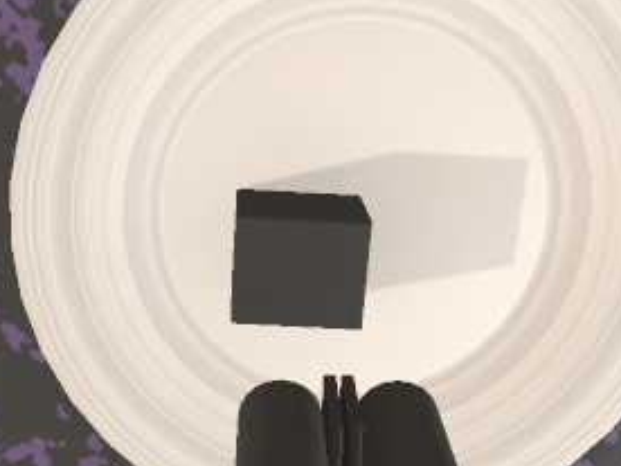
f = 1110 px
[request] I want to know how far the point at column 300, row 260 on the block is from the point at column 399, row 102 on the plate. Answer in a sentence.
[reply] The point at column 300, row 260 on the block and the point at column 399, row 102 on the plate are 2.8 inches apart.
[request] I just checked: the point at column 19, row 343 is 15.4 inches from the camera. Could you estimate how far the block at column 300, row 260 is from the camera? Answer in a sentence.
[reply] The distance from the camera to the block at column 300, row 260 is 13.7 inches.
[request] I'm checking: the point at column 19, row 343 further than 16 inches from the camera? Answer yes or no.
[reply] no
